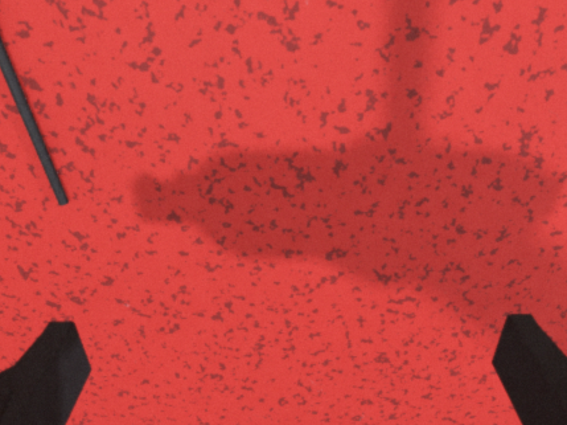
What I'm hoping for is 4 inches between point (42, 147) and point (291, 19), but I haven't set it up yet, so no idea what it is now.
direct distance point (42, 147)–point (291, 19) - 4.4 inches
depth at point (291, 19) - 6.1 inches
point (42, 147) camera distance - 7.1 inches
